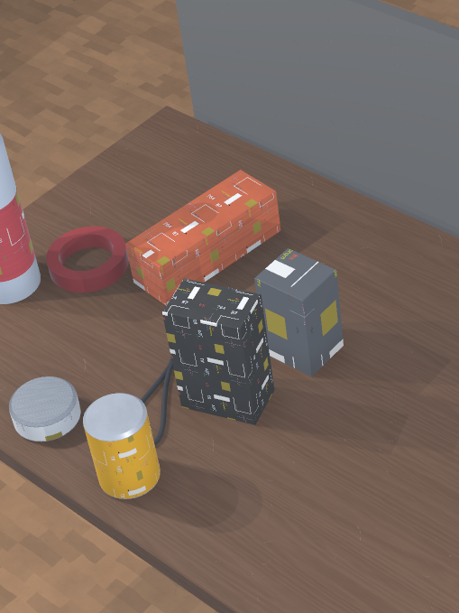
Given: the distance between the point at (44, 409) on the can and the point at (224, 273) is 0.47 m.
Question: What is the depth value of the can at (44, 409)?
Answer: 2.52 m

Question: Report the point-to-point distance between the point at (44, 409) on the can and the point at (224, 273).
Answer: 0.47 m

